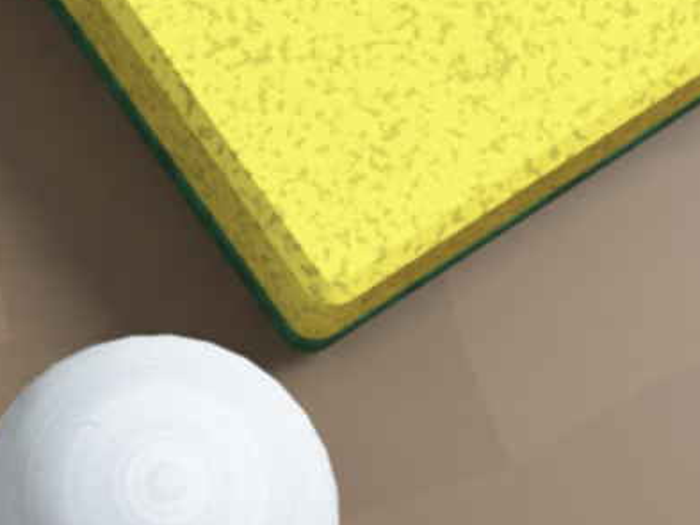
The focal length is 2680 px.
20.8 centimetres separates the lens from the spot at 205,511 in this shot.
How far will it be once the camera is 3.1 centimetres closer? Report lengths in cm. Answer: 17.7 centimetres
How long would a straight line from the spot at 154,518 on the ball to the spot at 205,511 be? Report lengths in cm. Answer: 0.4 centimetres
